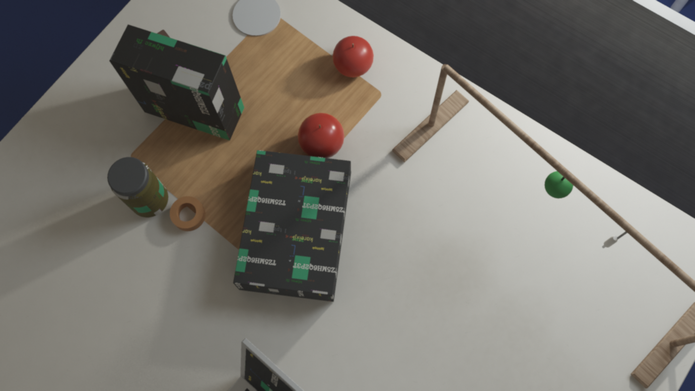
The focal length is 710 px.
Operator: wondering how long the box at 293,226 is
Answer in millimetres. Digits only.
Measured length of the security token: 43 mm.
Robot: 226
